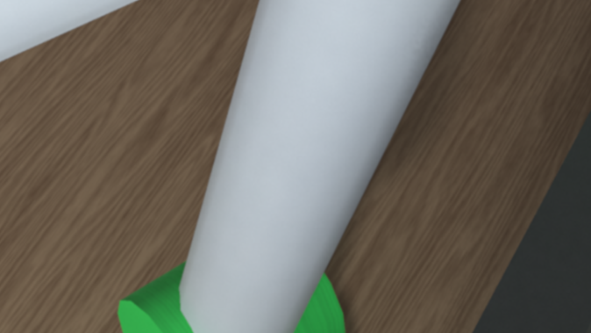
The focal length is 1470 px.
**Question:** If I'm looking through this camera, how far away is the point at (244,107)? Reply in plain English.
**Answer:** The distance between the lens and the point at (244,107) is 46.7 cm.

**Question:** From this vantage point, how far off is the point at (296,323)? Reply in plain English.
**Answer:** In camera coordinates, the point at (296,323) has a depth of 61.8 cm.

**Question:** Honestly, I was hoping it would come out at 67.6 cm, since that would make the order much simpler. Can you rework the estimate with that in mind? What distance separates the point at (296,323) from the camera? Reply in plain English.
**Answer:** The point at (296,323) is at a depth of 61.8 cm.

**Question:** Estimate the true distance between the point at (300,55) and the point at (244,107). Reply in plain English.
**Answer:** Going straight from the point at (300,55) to the point at (244,107) covers 5.5 cm.

